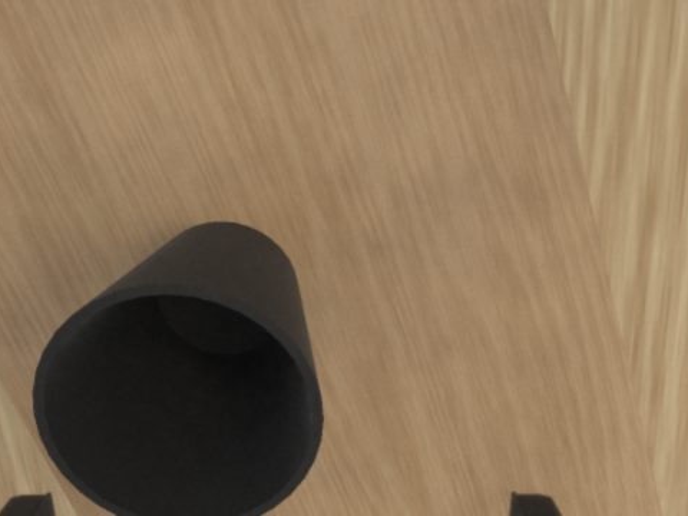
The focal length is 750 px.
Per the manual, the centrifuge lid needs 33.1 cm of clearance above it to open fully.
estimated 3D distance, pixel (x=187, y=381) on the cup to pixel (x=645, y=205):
17.2 cm
